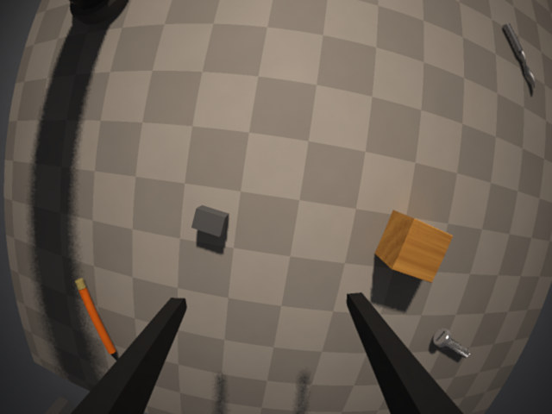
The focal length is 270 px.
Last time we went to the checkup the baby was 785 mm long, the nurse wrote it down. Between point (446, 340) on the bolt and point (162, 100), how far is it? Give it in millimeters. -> 399
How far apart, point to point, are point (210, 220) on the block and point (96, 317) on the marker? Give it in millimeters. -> 203
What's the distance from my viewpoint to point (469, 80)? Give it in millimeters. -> 228
